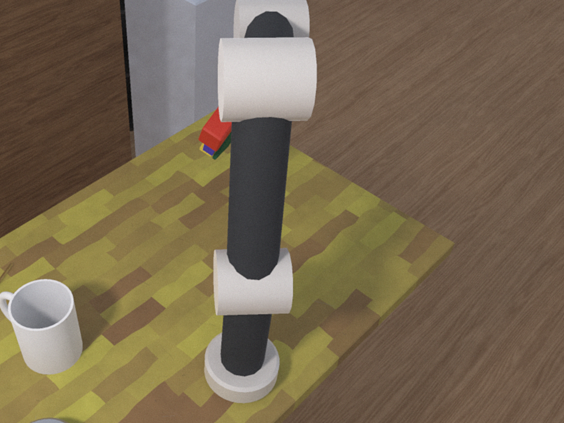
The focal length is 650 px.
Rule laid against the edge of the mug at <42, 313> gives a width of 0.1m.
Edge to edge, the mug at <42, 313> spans 0.1m.
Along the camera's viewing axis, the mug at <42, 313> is 1.14m out.
